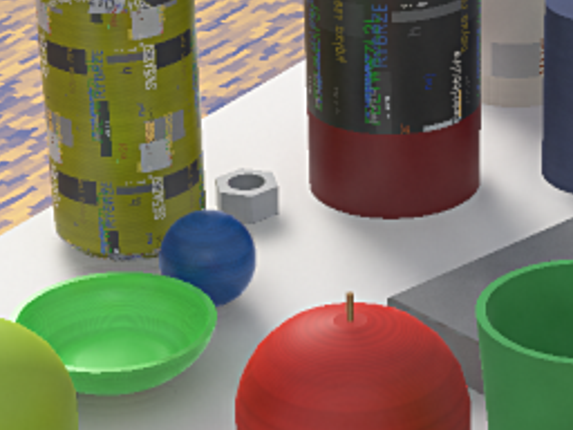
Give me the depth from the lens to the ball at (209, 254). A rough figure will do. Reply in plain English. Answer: Estimated at 0.98 meters.
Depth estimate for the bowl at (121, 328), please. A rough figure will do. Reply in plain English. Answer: Depth: 0.98 meters.
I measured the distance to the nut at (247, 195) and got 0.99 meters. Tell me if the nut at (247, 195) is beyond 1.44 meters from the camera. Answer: no
